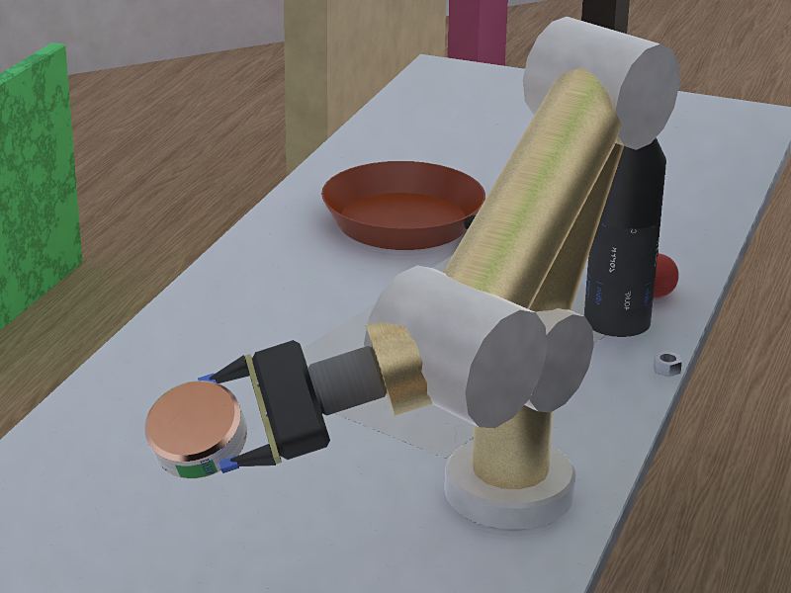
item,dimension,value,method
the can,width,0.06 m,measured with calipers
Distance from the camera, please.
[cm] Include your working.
Physical size = 6.0 cm (as stated)
Opposite edges: (152, 451), (240, 408)
Size in pixels = √((240 - 152)² + (451 - 408)²) = 98 px
Focal length ≈ 1710 px
Distance = focal length × physical size / size in pixels = 1710 × 6.0 / 98 = 104.7 cm
